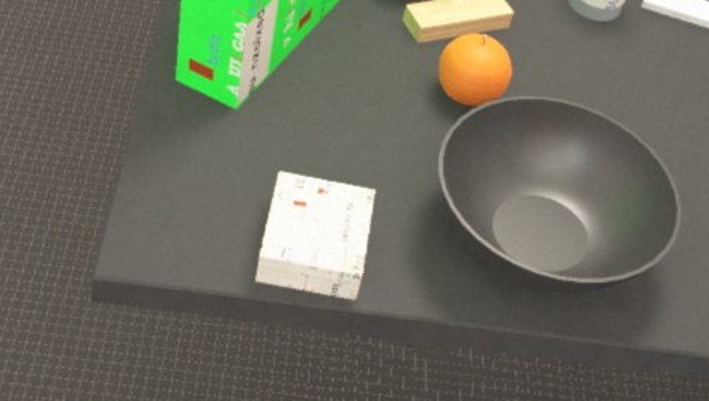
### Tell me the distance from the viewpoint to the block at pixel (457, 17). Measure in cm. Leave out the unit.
107.3

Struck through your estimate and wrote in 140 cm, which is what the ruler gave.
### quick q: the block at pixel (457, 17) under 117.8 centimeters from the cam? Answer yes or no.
no

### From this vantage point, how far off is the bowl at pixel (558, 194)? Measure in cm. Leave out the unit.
125.4

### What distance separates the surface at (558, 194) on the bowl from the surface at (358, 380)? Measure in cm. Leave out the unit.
111.6

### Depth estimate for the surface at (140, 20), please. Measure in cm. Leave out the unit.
287.8

